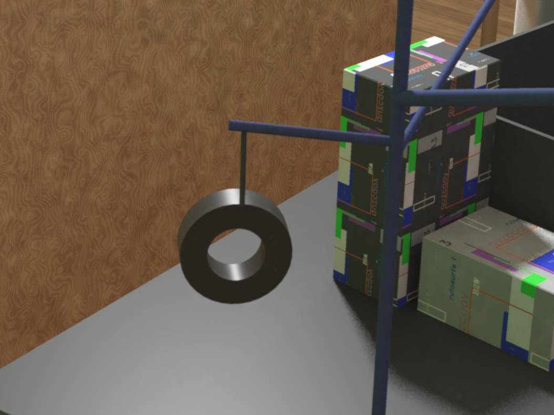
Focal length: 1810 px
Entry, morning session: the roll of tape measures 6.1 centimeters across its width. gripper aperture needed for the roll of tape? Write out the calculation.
Actual size ≈ 6.1 cm, as given
Answer: 6.1 cm
